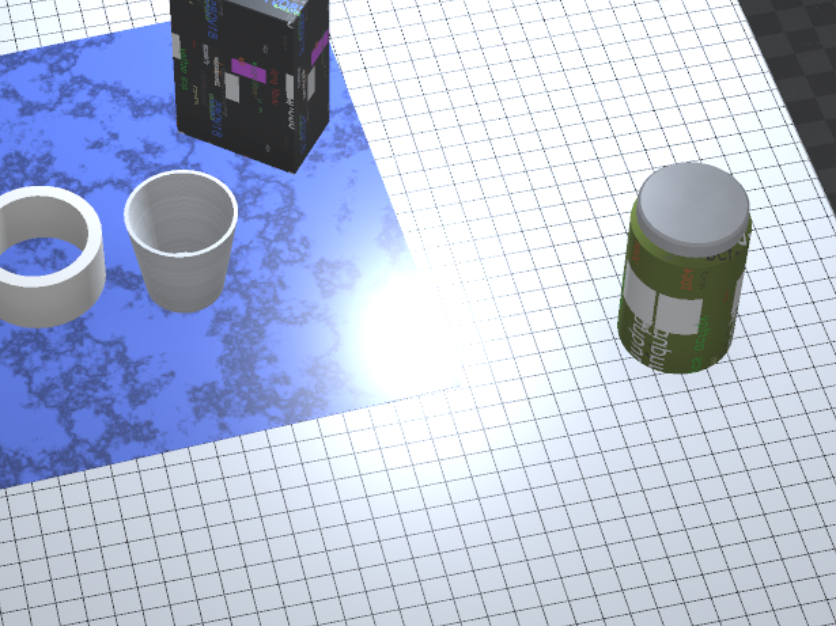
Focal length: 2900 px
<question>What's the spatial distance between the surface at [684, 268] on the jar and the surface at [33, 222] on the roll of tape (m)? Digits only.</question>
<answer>0.49</answer>
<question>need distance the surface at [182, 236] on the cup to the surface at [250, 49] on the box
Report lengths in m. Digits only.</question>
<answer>0.15</answer>
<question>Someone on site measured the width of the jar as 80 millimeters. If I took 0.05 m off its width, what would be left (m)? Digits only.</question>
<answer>0.03</answer>
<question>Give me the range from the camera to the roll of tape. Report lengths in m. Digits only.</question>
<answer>2.16</answer>
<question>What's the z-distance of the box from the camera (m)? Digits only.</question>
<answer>2.12</answer>
